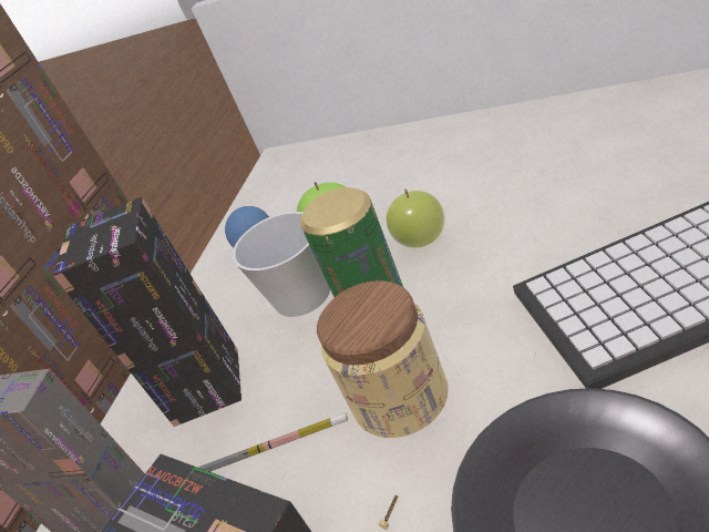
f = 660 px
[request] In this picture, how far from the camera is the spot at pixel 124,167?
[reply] Approx. 3369 mm.
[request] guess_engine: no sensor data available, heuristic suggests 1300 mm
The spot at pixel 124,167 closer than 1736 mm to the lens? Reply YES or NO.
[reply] NO.
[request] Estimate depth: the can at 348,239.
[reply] Approx. 562 mm.
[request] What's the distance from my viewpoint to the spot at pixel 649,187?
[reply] Approx. 652 mm.
